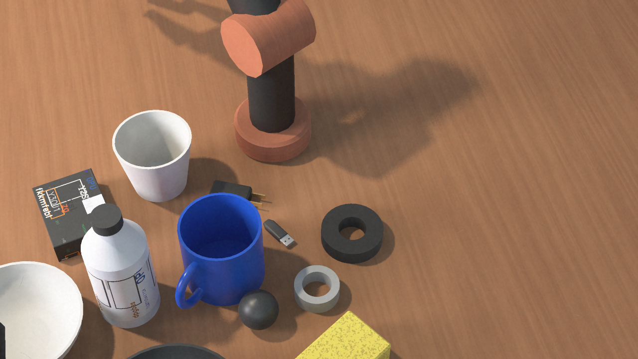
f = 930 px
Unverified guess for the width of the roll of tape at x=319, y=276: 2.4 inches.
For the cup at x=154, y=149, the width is 3.4 inches.
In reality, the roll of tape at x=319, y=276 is 1.9 inches wide.
